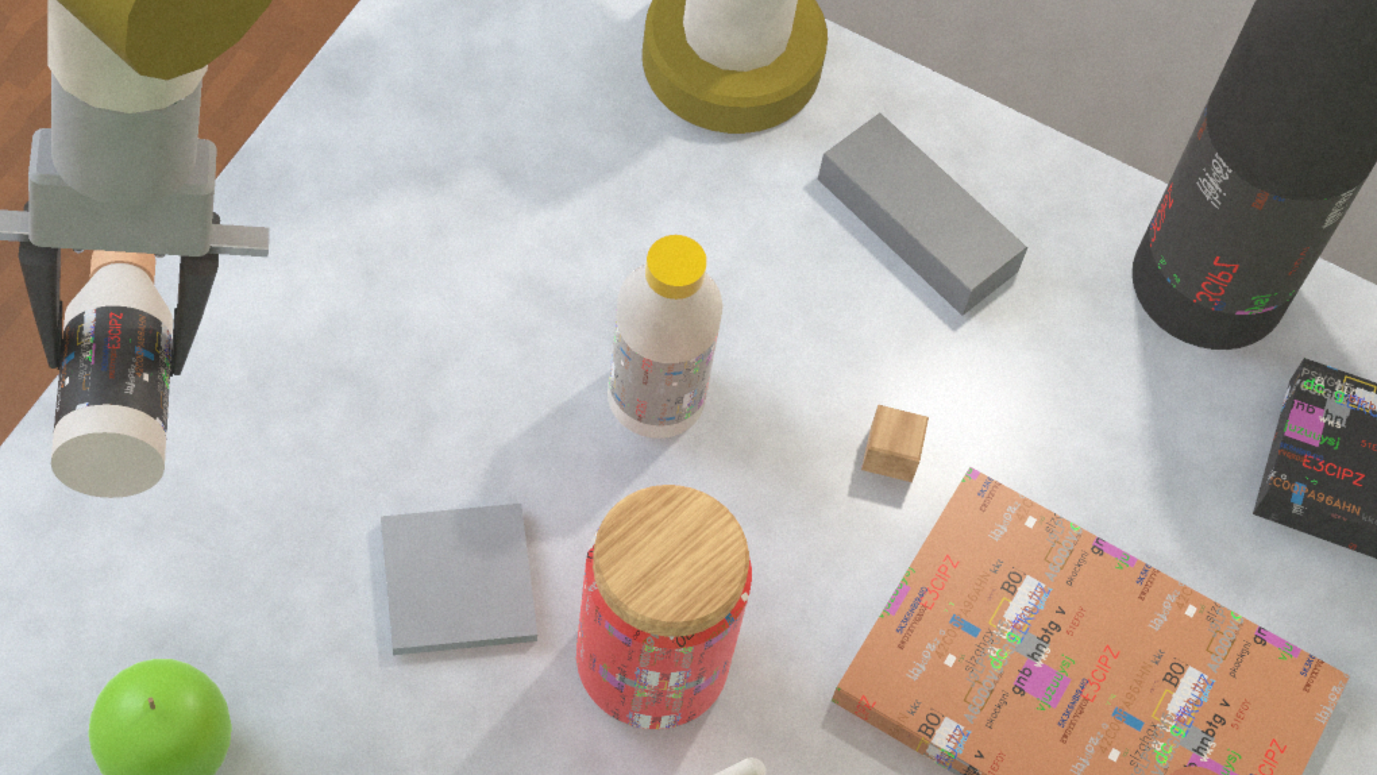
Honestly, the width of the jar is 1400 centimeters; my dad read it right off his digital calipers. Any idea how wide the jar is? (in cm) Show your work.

1400 centimeters can't be right, so I'll go by the picture.
Depth ≈ 110.9 cm
Edge pixels: (582, 591), (740, 622)
Apparent span = √((740 − 582)² + (622 − 591)²) = 161 px
Focal length ≈ 2360 px
Real span = depth × apparent span ÷ focal length = 110.9 × 161 ÷ 2360 = 7.6 cm
